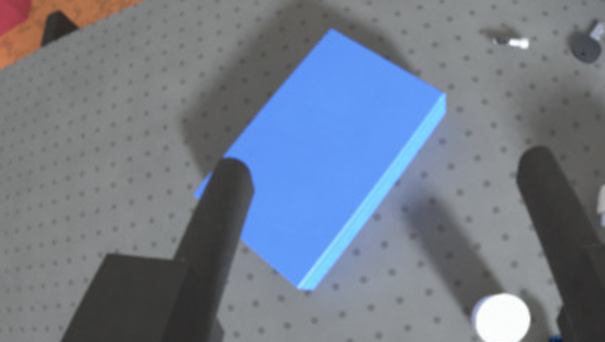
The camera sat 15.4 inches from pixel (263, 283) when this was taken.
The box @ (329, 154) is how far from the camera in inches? 14.2 inches
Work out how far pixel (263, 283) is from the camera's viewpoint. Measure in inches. 15.4 inches
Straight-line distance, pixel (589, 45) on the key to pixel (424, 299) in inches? 11.3 inches
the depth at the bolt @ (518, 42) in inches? 14.8 inches
